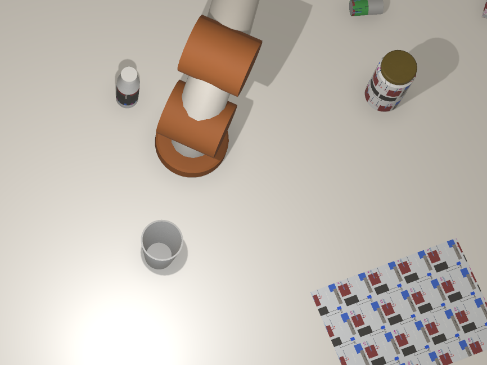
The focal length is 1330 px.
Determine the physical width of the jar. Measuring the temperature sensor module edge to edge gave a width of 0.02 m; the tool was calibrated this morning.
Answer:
0.07 m.
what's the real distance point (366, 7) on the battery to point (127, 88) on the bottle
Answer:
0.51 m.
